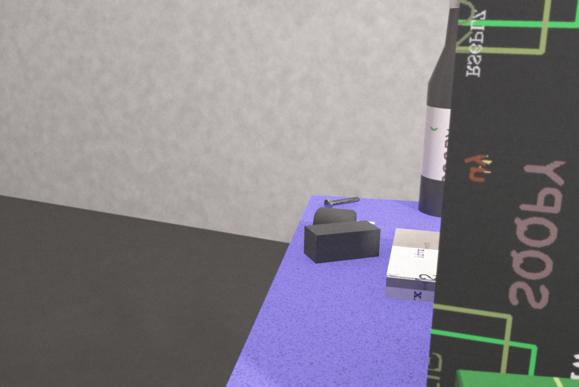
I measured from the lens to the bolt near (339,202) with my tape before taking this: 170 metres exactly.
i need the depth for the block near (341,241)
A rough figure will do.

0.55 metres.

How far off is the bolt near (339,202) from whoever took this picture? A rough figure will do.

I think there's been a mix-up: it looks like 0.71 metres, not 170 metres.

